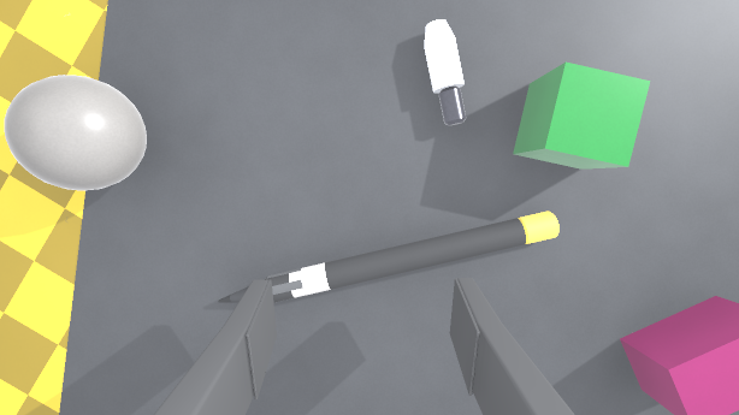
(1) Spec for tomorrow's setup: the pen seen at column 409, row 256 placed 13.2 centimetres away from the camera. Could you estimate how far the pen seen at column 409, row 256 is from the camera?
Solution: 15.1 centimetres.
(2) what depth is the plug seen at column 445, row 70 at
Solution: Roughly 14.4 centimetres.
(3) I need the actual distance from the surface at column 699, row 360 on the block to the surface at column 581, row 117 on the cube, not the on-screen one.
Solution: roughly 9.6 centimetres
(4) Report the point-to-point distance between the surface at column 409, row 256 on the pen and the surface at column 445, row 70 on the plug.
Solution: It comes to 7.2 centimetres.
